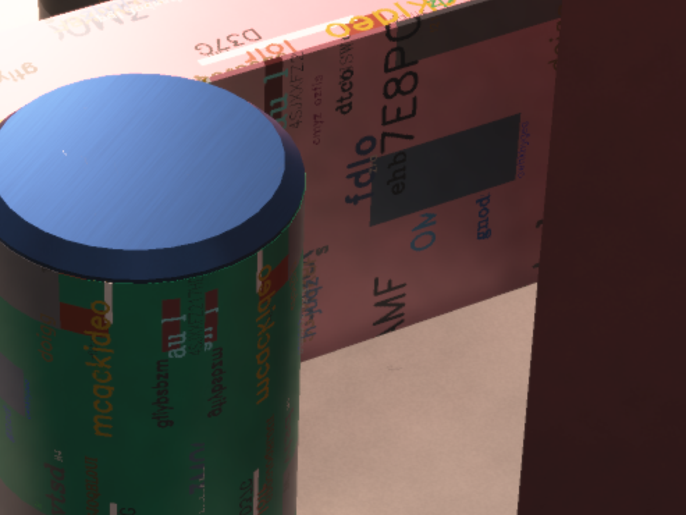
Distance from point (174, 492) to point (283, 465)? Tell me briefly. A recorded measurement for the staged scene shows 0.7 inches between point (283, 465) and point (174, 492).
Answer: 0.7 inches
